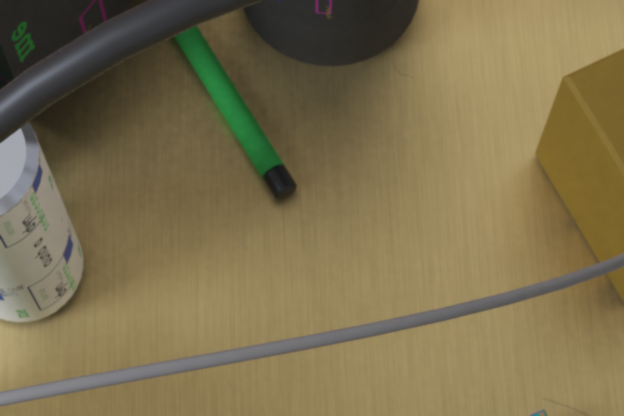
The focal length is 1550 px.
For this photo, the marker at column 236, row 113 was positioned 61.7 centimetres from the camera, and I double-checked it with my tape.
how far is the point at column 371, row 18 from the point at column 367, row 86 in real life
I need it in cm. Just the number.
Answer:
3.8
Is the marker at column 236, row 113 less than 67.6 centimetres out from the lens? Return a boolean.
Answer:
True
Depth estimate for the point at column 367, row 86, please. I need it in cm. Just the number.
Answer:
63.3
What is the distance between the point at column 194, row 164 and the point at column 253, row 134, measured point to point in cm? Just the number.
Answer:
2.7
